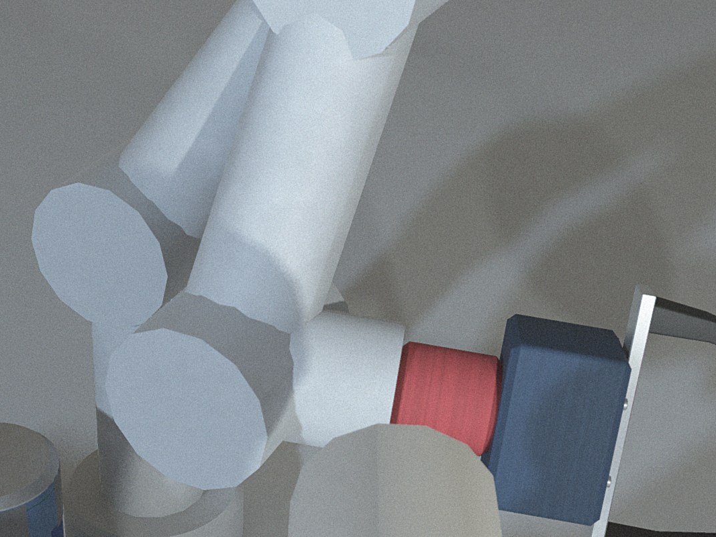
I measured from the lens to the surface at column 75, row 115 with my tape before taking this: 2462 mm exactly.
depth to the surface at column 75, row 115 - 2462 mm
